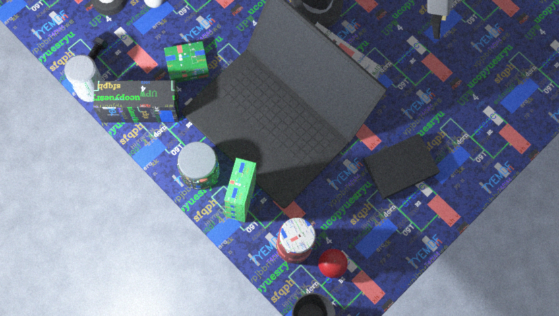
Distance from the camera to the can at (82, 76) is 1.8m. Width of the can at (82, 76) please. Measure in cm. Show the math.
Distance = 180.0 cm (given)
Edge pixels: (72, 85), (97, 69)
Apparent size = sqrt((97 - 72)^2 + (85 - 69)^2) = 30 px
Focal length: about 760 px
Physical size = distance * apparent size / focal length = 180.0 * 30 / 760 = 7.1 cm
